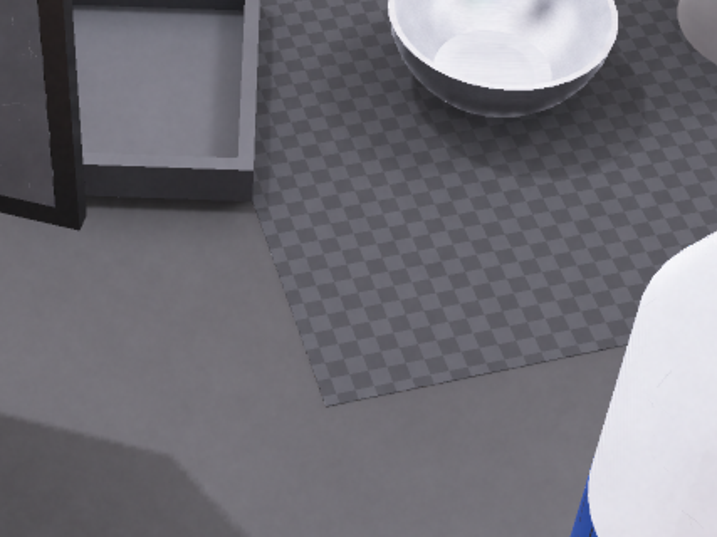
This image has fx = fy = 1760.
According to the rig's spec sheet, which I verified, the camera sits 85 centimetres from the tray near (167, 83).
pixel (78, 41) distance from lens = 86.5 centimetres
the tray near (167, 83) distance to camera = 85 centimetres
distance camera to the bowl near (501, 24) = 88.7 centimetres
